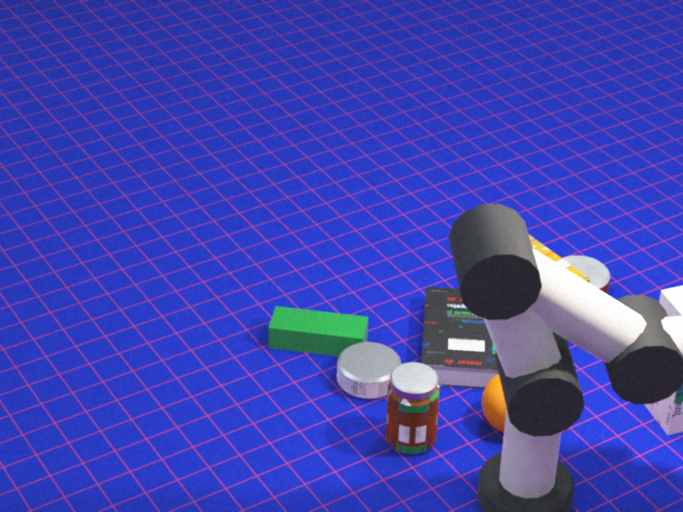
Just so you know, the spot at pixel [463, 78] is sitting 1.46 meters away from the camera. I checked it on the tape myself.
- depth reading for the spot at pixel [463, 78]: 1.46 meters
